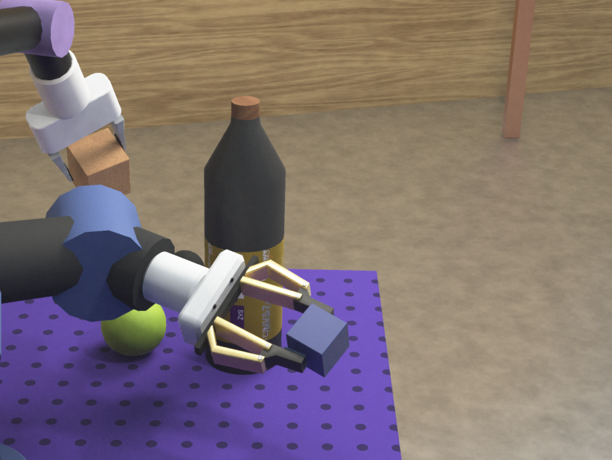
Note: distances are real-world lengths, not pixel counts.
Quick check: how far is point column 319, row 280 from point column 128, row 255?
Approx. 0.439 meters
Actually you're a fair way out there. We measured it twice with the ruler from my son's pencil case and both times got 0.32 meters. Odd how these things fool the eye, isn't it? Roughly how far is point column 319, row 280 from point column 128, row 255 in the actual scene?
0.32 meters
